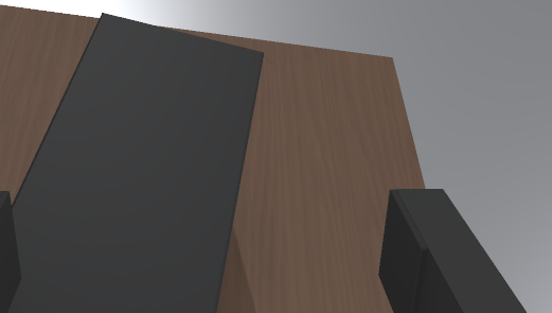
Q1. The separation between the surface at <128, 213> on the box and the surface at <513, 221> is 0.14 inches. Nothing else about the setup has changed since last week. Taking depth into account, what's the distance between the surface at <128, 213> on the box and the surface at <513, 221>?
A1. It looks closer to 7.4 inches, so I'd double-check that 0.14 inches.

